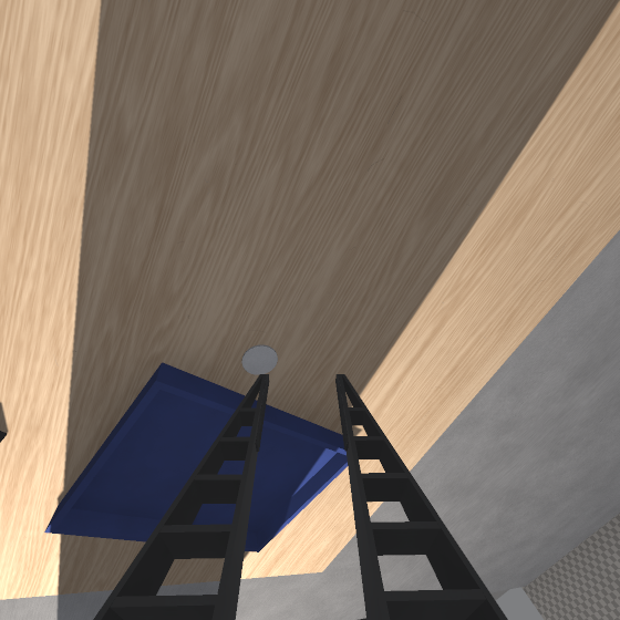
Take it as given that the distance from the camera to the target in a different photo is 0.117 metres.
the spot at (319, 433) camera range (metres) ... 0.222
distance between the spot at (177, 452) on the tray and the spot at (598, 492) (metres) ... 0.729
